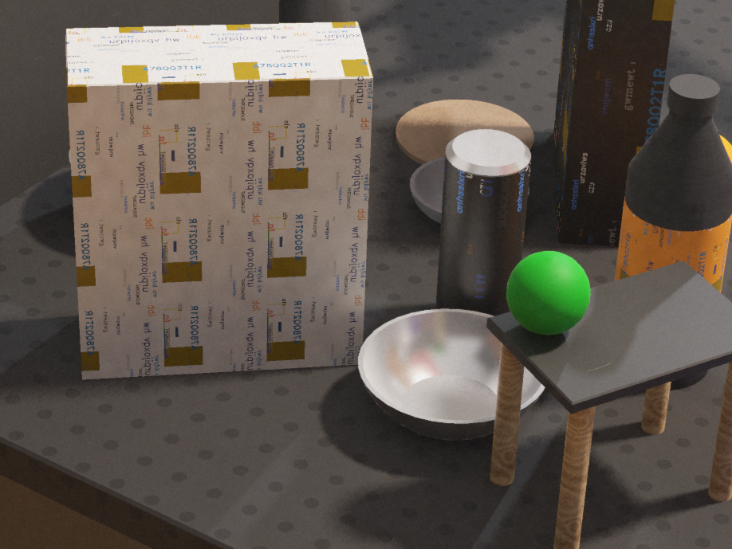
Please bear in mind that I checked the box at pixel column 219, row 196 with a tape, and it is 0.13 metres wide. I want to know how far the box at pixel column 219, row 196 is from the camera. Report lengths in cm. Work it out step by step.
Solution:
Real span ≈ 13.0 cm (your figure)
Endpoints: (74, 204), (368, 190)
Apparent span = √((368 − 74)² + (204 − 190)²) = 294 px
Focal length ≈ 2120 px
Distance from the camera = focal length × real span ÷ apparent span = 2120 × 13.0 ÷ 294 = 93.7 cm
